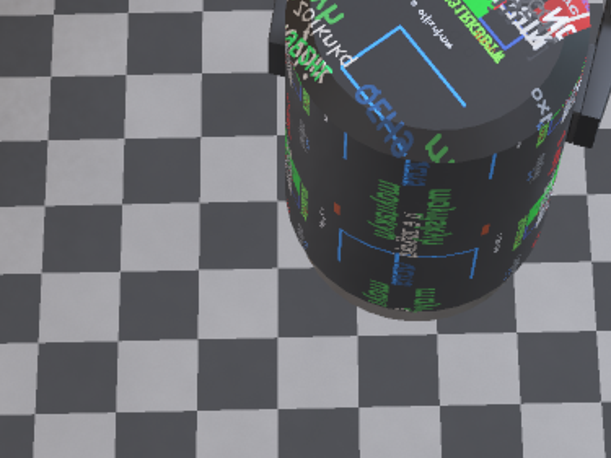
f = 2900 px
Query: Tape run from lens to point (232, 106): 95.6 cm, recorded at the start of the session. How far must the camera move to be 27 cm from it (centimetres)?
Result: 68.6 cm
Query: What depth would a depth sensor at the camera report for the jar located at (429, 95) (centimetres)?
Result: 56 cm
